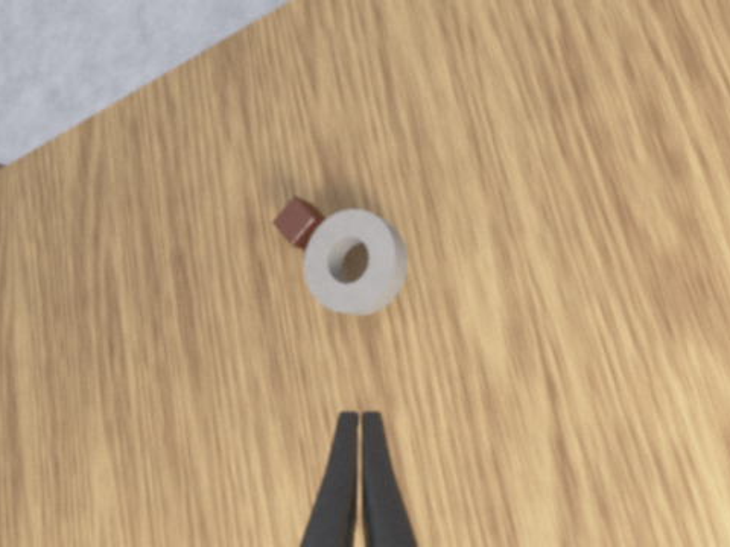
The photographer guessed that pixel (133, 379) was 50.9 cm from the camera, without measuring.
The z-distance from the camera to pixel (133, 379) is 53.5 cm.
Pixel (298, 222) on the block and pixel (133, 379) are 20.7 cm apart.
